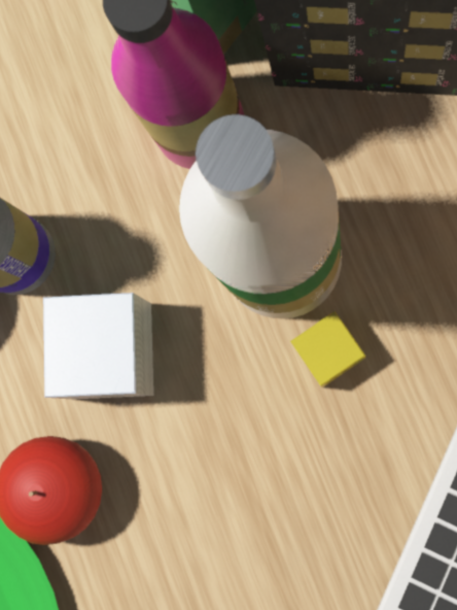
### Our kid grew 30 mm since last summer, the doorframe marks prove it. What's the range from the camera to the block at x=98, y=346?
around 688 mm

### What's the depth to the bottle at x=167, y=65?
around 583 mm

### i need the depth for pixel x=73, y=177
around 765 mm

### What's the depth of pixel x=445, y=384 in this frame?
around 728 mm

